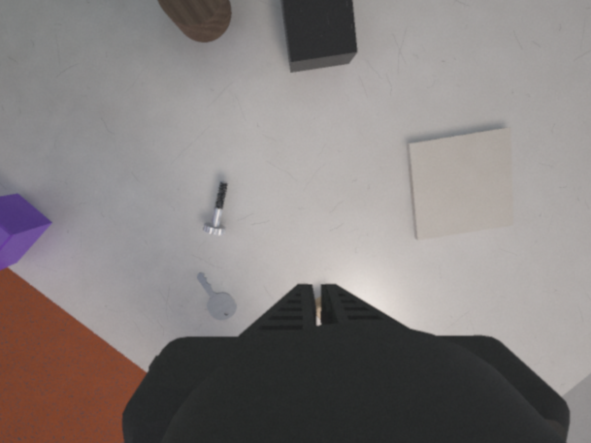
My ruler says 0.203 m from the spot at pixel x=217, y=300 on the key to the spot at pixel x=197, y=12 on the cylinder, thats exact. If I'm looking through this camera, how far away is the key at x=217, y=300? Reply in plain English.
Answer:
In camera coordinates, the key at x=217, y=300 has a depth of 0.279 m.
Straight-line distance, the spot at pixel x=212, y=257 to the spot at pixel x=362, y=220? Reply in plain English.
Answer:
The distance from the spot at pixel x=212, y=257 to the spot at pixel x=362, y=220 is 0.122 m.
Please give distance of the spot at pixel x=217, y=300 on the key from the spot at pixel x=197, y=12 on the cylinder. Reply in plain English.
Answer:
The vector from the spot at pixel x=217, y=300 on the key to the spot at pixel x=197, y=12 on the cylinder has a length of 0.203 m.
